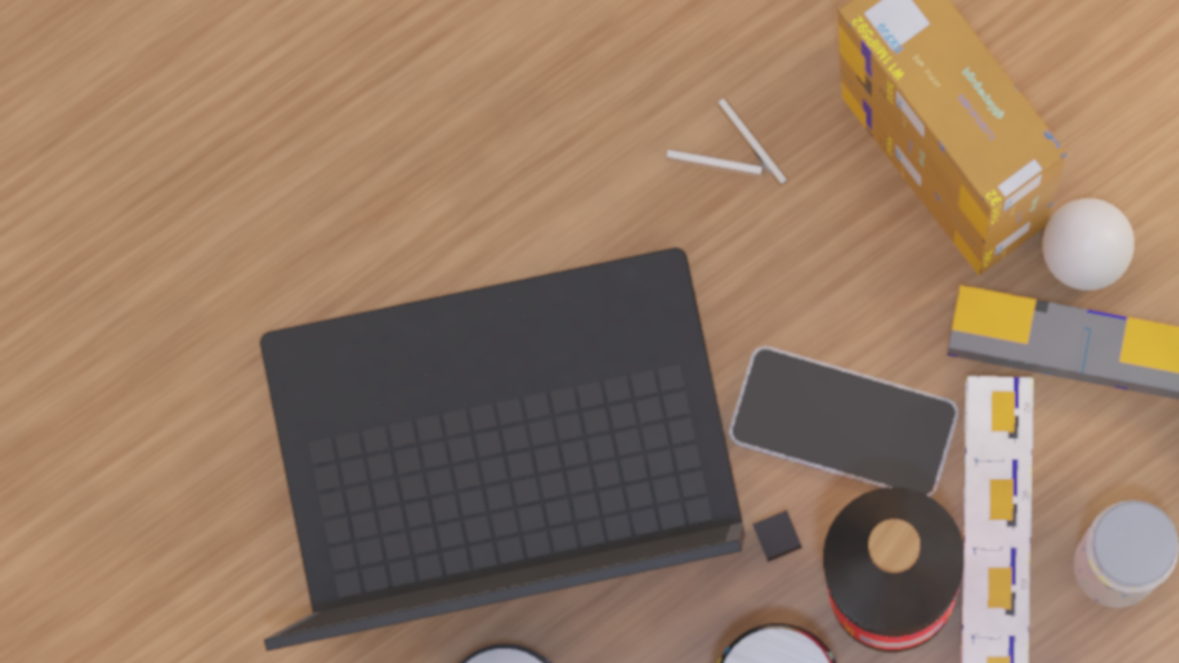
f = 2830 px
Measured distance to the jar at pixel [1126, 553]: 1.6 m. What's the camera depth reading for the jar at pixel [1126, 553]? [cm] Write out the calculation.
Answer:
Distance ≈ 160.0 cm (as stated)
There's nothing to calculate: the depth is 160.0 cm.
